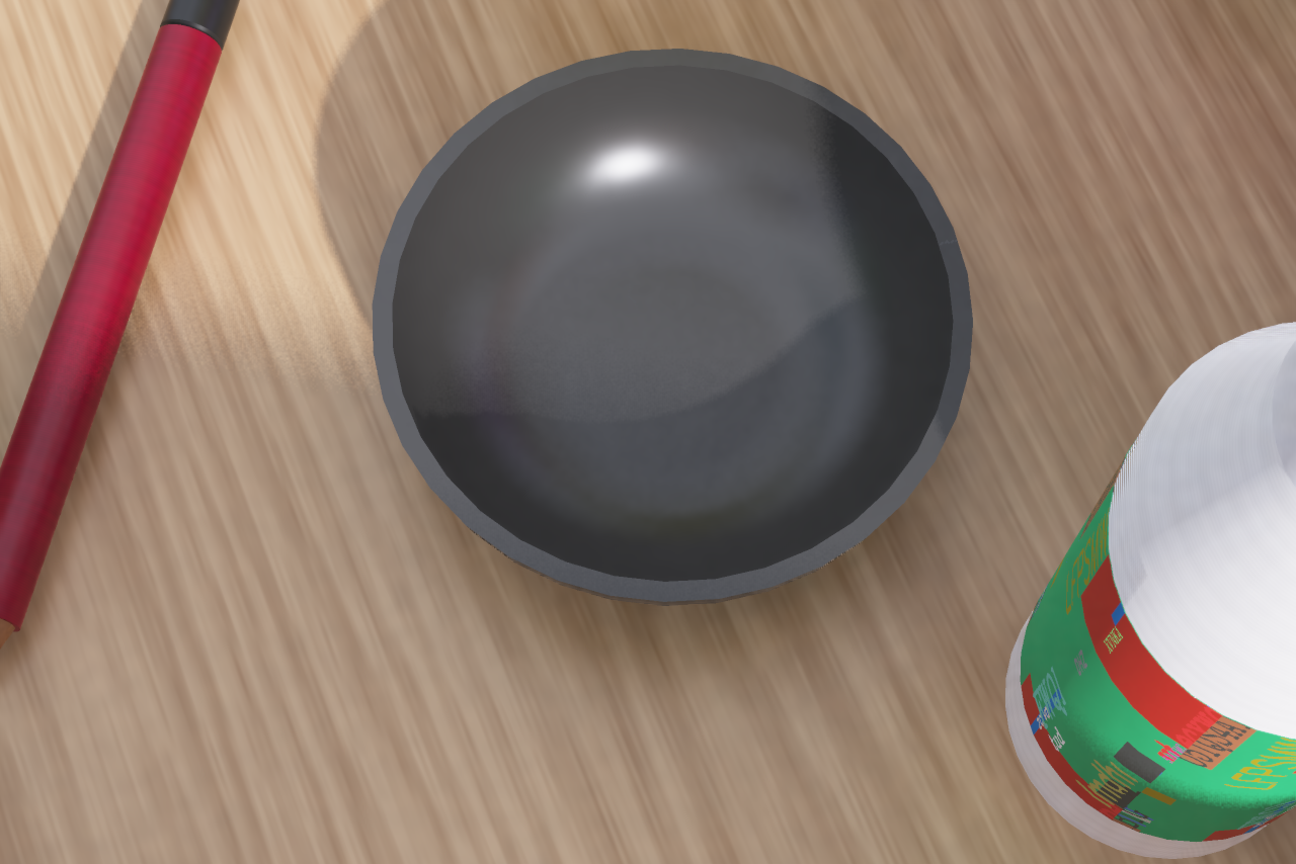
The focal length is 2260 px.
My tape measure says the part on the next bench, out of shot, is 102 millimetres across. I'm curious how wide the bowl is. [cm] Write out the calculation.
Depth ≈ 33.8 cm
Edge pixels: (461, 519), (882, 130)
Span in pixels = √((882 - 461)² + (519 - 130)²) = 573 px
Physical span = depth × span in pixels / focal length = 33.8 × 573 / 2260 = 8.6 cm
